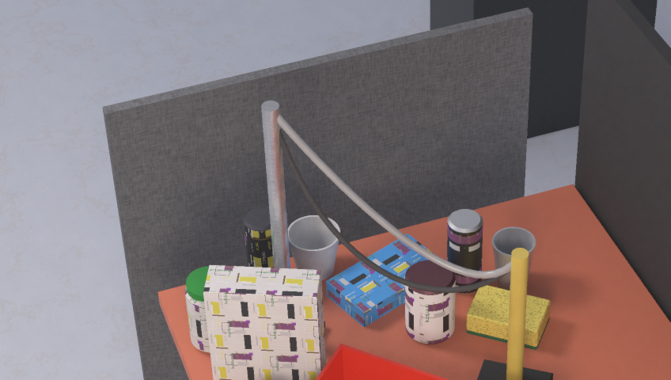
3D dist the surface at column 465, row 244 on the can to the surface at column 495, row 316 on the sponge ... 0.4 ft
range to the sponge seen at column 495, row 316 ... 8.5 ft
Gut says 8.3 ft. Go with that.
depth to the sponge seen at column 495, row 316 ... 8.5 ft
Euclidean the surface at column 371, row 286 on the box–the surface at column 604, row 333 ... 1.2 ft
